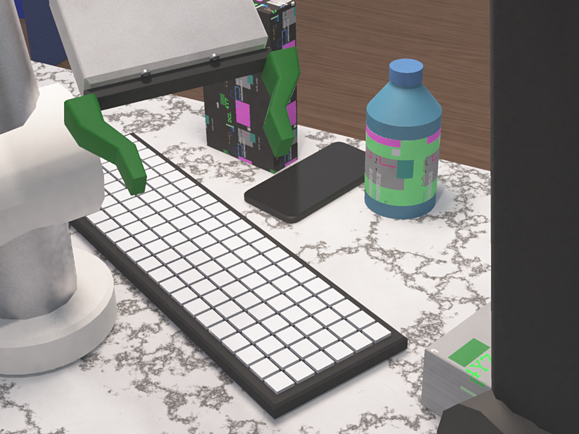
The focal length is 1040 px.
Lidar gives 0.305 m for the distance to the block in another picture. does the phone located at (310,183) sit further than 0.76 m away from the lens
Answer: yes
